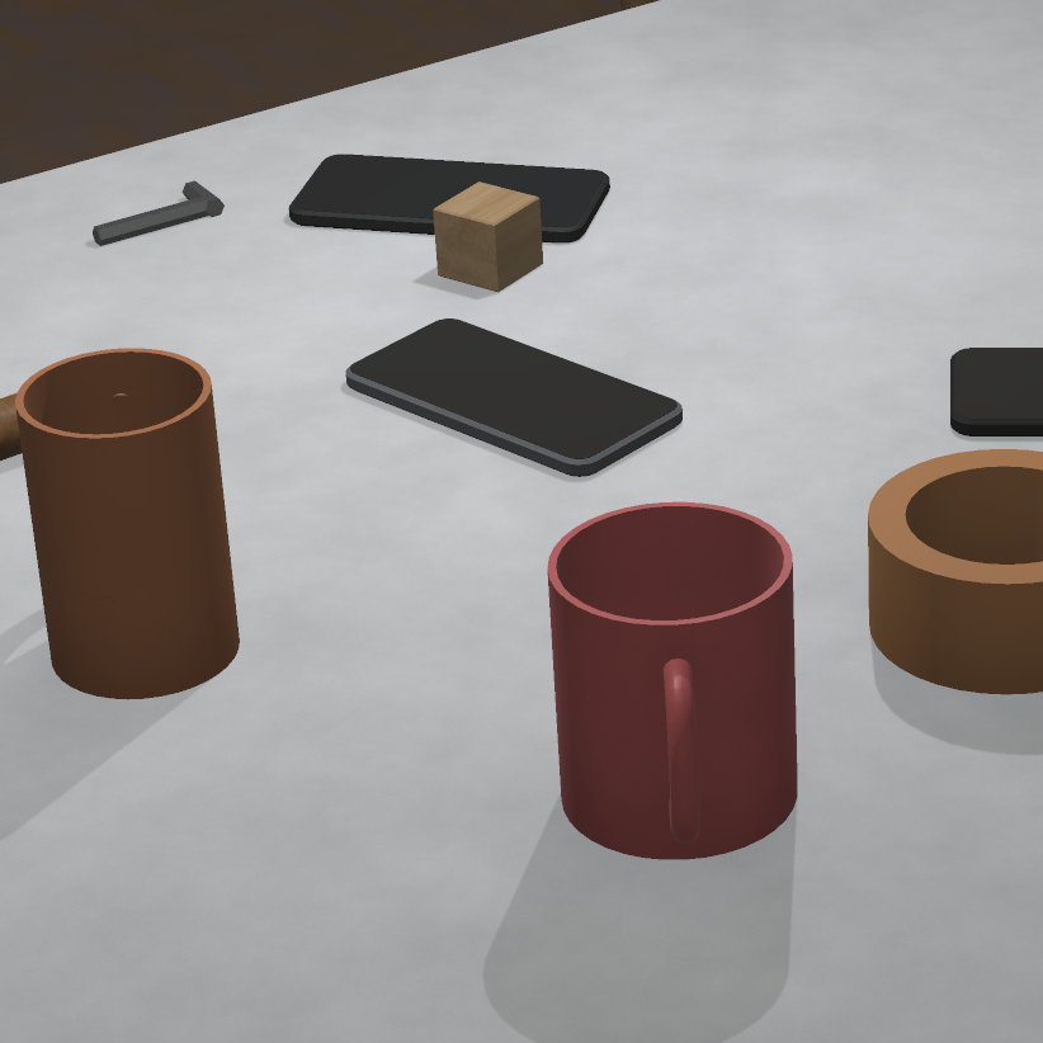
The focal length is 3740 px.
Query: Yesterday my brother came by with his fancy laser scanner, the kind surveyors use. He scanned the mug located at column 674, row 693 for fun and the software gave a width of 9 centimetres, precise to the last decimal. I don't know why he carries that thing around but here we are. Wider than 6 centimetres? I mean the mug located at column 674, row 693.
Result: yes
